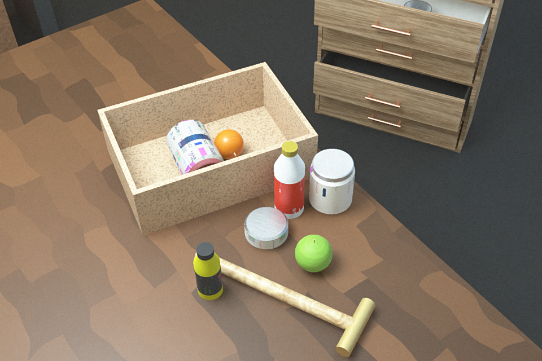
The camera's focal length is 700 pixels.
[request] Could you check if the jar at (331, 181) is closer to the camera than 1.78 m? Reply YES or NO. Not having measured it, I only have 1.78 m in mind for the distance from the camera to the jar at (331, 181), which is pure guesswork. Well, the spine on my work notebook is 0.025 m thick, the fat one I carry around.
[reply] YES
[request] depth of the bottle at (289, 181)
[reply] around 1.31 m
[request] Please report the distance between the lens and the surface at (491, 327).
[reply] around 1.22 m
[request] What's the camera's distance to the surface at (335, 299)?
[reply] around 1.26 m
